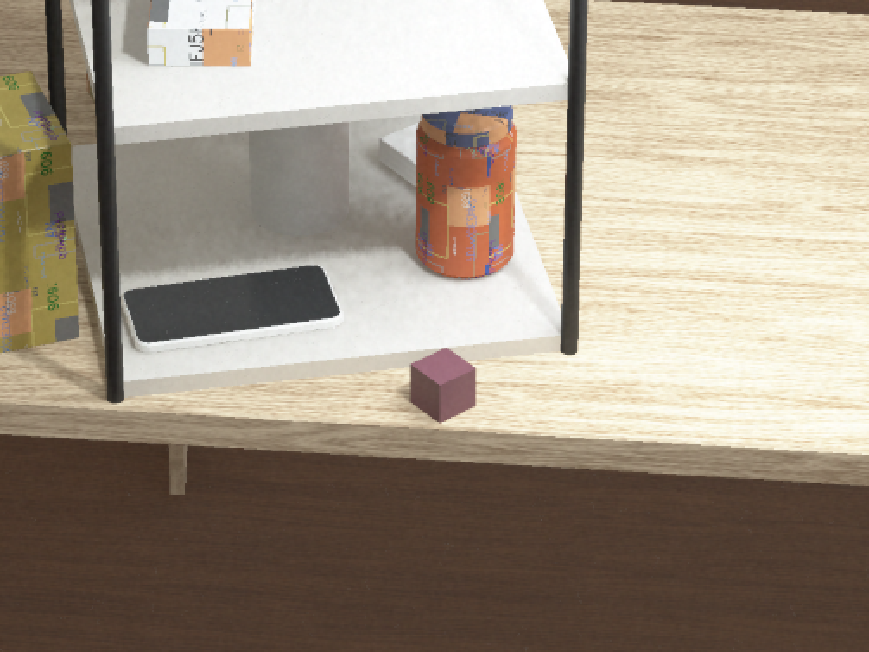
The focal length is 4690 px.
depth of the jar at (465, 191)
Maybe 3.27 meters.

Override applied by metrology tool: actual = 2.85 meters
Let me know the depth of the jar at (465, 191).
No need to estimate: it's 2.85 meters.

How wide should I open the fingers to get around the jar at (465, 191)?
0.06 meters wide.

